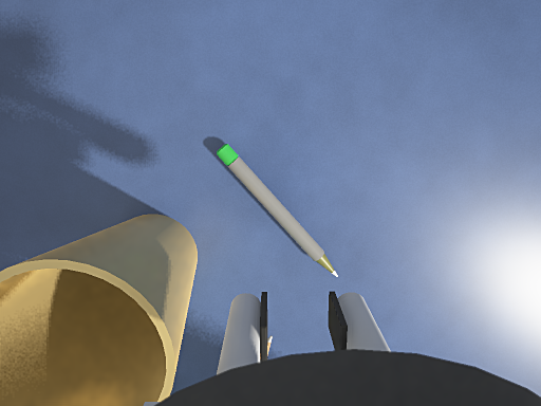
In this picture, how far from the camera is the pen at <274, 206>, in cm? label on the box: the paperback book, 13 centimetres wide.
Maybe 19.6 centimetres.
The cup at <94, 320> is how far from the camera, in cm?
I'd say 17.5 centimetres.
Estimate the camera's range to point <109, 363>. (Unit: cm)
I'd say 15.9 centimetres.
